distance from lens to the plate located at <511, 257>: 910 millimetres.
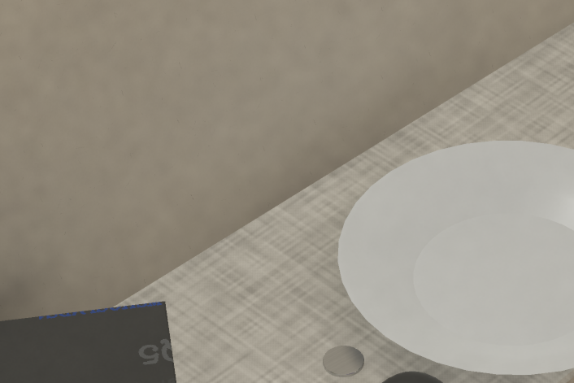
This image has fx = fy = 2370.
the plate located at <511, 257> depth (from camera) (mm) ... 910
